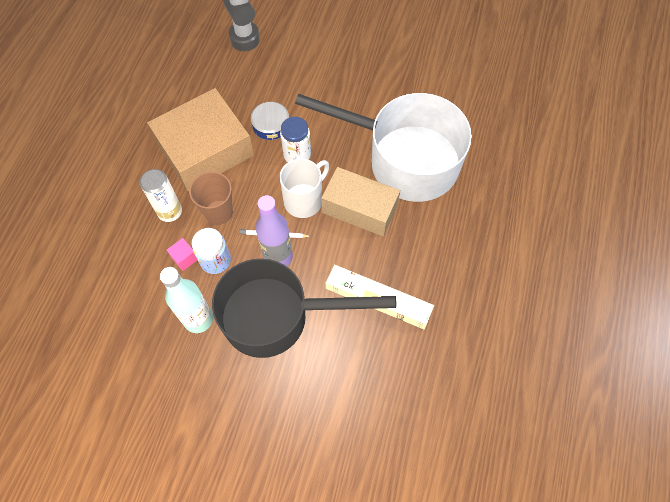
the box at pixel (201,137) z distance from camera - 1302 mm
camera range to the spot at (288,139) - 1274 mm
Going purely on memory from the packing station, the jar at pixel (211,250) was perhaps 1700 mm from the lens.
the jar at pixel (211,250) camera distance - 1179 mm
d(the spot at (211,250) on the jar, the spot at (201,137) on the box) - 272 mm
